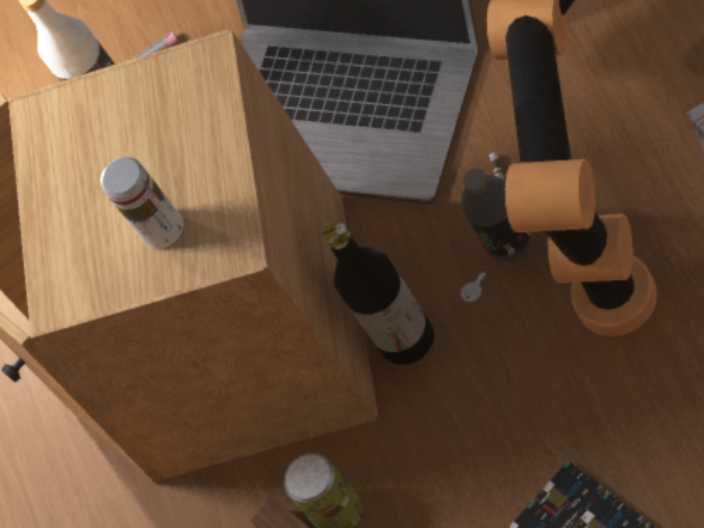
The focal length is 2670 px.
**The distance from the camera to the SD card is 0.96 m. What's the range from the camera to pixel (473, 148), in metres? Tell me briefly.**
The depth at pixel (473, 148) is 3.58 m.

